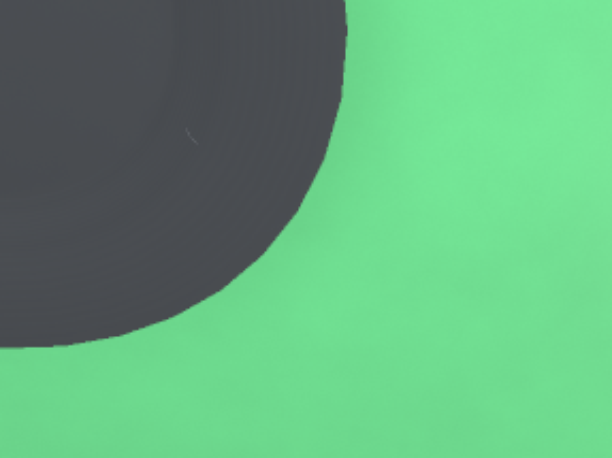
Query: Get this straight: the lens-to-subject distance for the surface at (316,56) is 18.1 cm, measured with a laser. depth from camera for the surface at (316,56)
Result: You said it's 18.1 cm.
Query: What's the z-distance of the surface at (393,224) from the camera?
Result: That's 21 cm.
